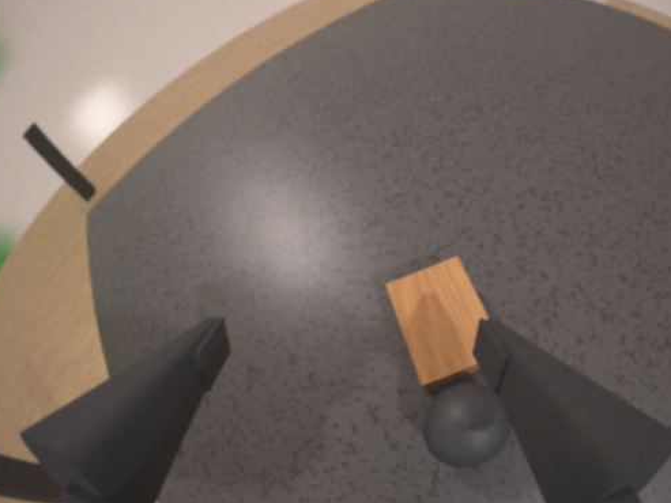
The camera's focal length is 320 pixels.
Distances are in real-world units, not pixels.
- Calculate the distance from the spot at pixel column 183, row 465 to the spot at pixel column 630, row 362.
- 0.275 m
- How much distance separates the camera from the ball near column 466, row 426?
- 0.104 m
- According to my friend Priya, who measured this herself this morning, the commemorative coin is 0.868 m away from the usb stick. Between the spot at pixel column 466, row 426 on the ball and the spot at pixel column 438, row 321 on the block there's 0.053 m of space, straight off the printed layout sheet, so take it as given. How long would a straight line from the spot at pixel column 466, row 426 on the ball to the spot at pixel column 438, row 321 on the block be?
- 0.053 m
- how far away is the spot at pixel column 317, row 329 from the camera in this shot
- 0.187 m
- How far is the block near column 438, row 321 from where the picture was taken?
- 0.143 m
